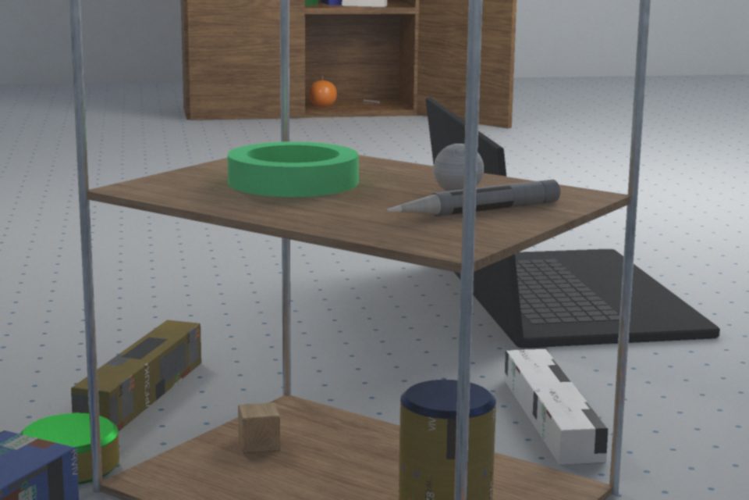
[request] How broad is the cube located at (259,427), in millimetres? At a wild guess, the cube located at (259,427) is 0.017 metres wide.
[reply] 37
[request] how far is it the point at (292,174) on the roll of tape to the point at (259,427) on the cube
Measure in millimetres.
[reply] 261
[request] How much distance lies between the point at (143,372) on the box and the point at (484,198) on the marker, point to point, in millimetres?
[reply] 449
